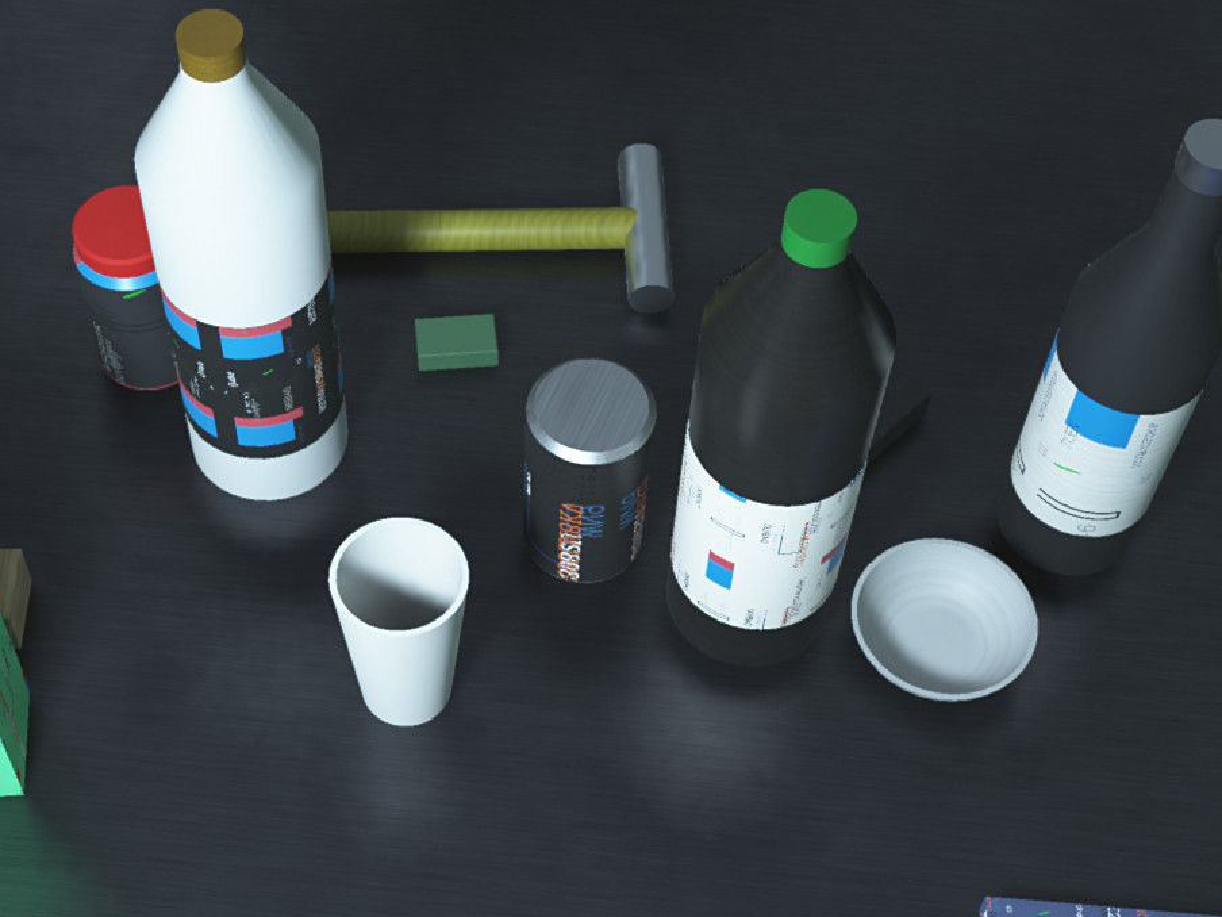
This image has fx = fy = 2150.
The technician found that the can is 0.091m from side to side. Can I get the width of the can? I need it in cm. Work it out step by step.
Actual size = 9.1 cm (given)
There's nothing to calculate: the width is 9.1 cm.
